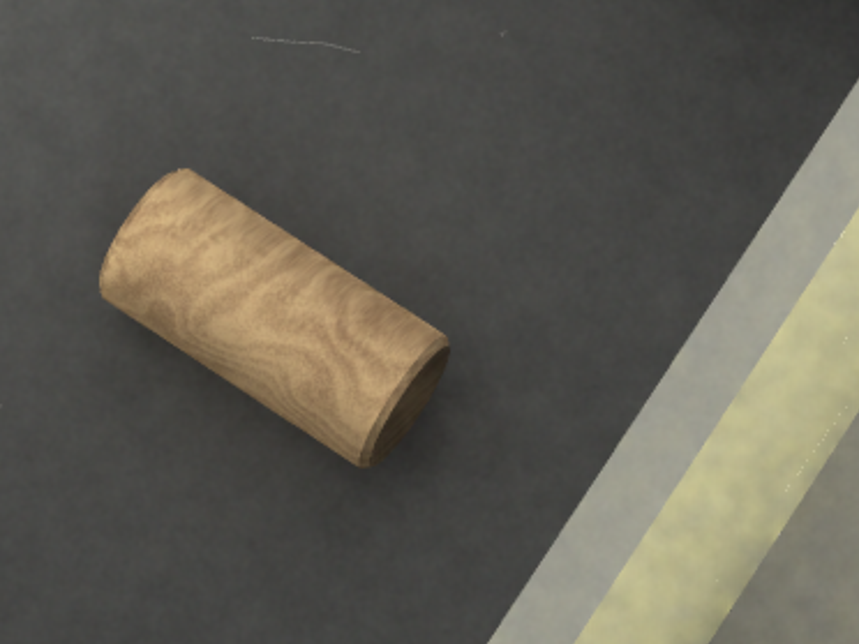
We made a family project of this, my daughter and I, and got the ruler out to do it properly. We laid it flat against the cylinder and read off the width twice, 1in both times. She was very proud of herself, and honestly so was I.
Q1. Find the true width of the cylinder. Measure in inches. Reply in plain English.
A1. 1in

